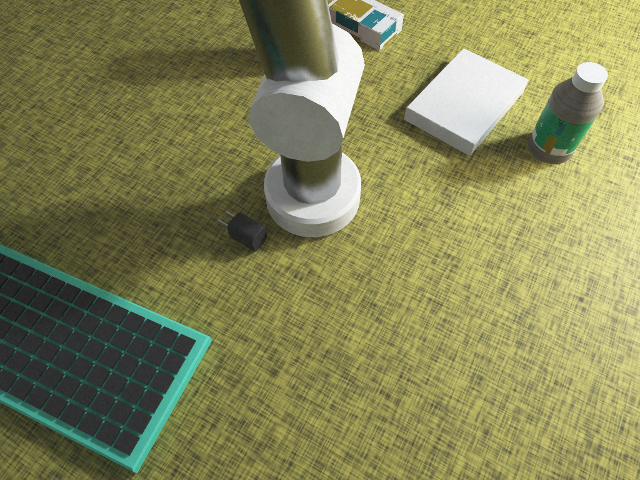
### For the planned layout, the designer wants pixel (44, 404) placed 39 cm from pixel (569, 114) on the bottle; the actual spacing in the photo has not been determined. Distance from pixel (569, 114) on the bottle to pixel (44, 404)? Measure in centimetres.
58.5 cm

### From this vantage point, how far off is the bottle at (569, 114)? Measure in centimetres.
54.9 cm

